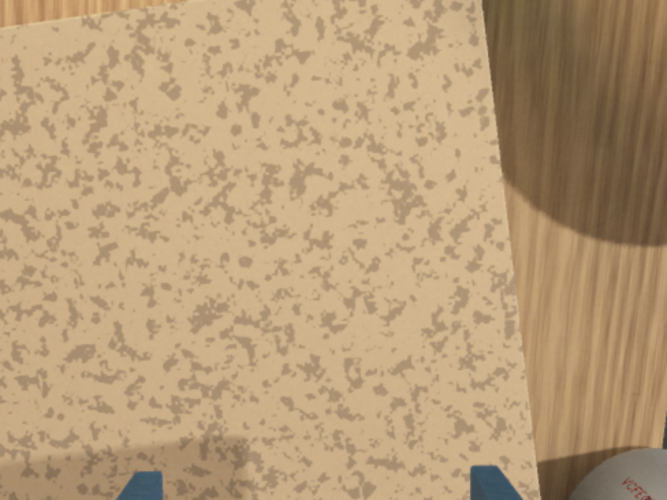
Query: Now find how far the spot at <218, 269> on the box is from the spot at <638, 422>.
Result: 195 mm
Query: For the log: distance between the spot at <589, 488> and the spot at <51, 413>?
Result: 202 mm
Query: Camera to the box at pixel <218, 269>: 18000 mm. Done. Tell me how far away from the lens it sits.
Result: About 160 mm, going by the photo. Is 18000 mm a typo?
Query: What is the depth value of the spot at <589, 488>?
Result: 250 mm
